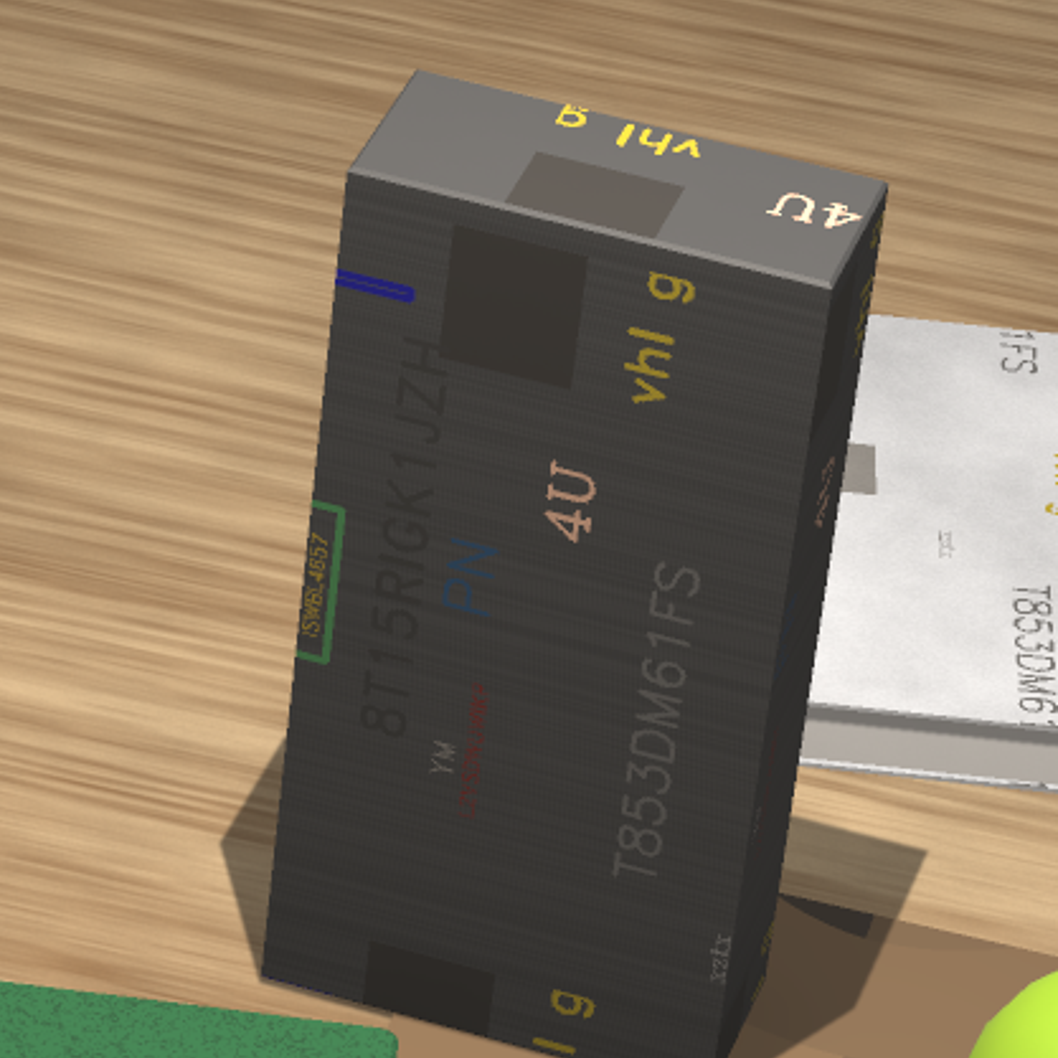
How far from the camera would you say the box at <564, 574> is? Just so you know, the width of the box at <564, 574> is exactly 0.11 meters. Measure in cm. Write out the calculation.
Actual size ≈ 11.0 cm (as stated)
Edge pixels: (307, 543), (818, 623)
Apparent size = √((818 - 307)² + (623 - 543)²) = 517 px
Focal length ≈ 7030 px
Depth = focal length × actual size / apparent size = 7030 × 11.0 / 517 = 149.6 cm
